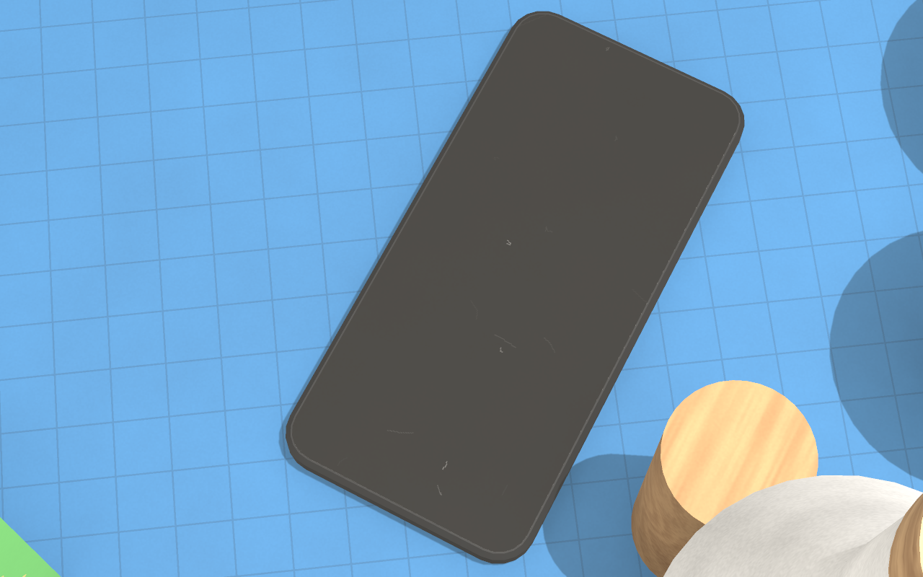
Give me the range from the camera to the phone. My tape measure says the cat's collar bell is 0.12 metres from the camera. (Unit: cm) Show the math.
True span ≈ 7.7 cm
Endpoints: (401, 222), (635, 342)
Span in the image = sqrt((635 - 401)^2 + (342 - 222)^2) = 263 px
Focal length ≈ 1900 px
Depth = focal length * true span / span in the image = 1900 * 7.7 / 263 = 55.6 cm
